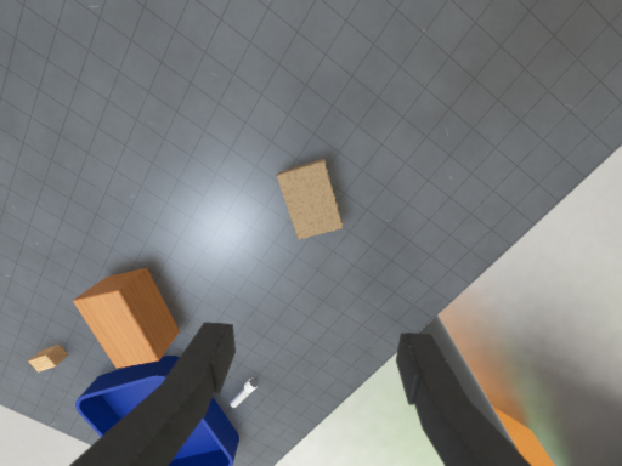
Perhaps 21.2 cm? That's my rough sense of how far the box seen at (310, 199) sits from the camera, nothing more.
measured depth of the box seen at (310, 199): 27.2 cm
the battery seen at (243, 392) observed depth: 37.9 cm
